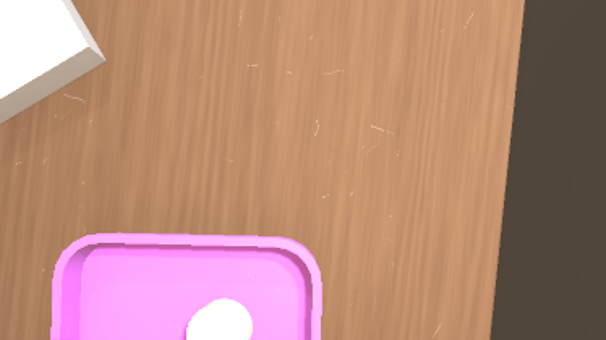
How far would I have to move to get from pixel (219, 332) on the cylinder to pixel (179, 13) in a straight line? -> Close to 28.7 centimetres.
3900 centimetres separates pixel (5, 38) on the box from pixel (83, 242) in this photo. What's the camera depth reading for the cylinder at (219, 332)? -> 29.8 centimetres.
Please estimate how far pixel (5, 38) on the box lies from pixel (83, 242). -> 3900 centimetres can't be right. It looks like about 18.4 centimetres.
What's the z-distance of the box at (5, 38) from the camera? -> Looks like 33.3 centimetres.
